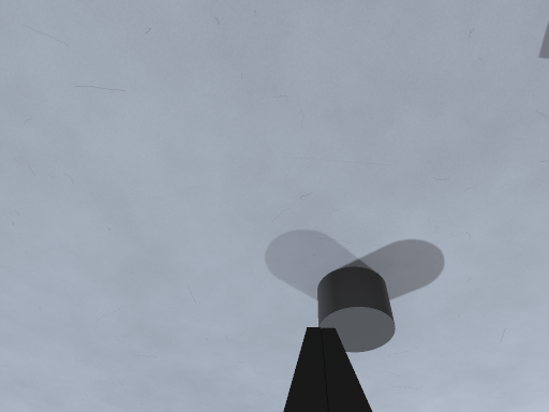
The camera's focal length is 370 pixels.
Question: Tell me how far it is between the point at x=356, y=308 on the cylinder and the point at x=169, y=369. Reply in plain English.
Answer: Roughly 162 millimeters in a straight line.

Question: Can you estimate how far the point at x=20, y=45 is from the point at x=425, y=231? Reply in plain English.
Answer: Roughly 180 millimeters in a straight line.

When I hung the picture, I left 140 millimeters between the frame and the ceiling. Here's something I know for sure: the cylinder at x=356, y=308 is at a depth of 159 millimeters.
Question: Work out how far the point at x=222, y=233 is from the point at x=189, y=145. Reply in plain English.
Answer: 45 millimeters

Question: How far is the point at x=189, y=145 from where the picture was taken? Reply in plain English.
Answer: The camera is 145 millimeters from the point at x=189, y=145.

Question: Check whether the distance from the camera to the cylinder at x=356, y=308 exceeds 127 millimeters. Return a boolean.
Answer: True

